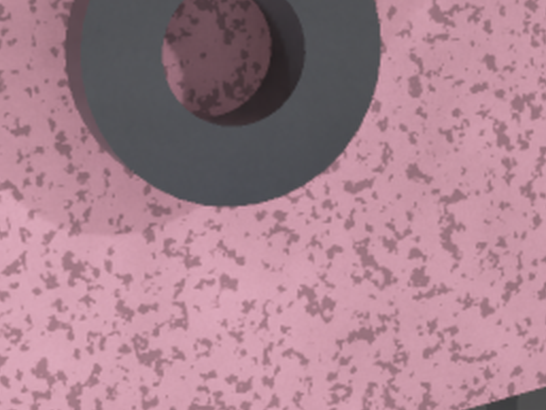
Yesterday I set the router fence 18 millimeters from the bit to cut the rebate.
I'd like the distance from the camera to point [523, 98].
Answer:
about 251 millimeters
